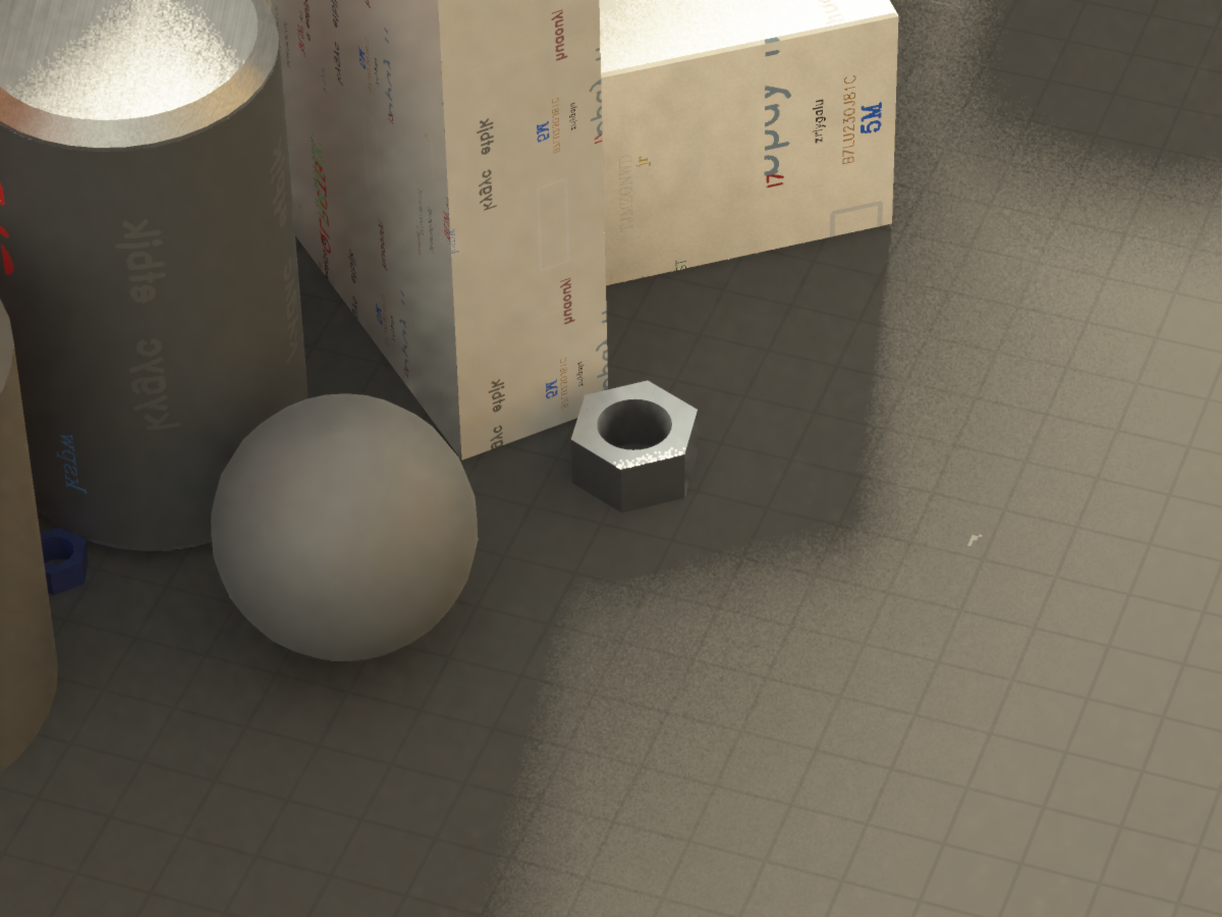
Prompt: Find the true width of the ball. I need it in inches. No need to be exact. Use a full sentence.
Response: The ball has a width of 2 inches.

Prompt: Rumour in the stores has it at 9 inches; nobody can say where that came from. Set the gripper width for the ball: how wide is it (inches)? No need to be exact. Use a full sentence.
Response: The width of the ball is 2 inches.

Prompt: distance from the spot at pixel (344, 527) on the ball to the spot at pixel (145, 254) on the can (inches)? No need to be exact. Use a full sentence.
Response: The 3D distance between the spot at pixel (344, 527) on the ball and the spot at pixel (145, 254) on the can comes to 3 inches.

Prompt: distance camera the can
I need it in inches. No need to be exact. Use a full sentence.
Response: The can is at a depth of 39 inches.

